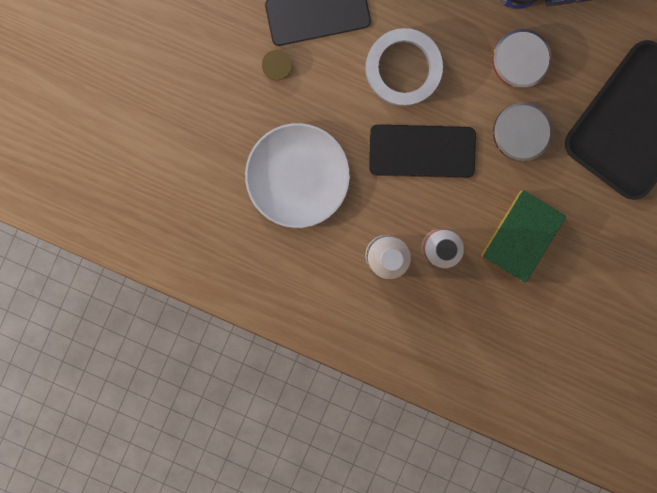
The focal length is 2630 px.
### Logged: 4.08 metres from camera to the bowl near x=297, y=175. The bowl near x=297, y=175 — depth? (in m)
4.08 metres

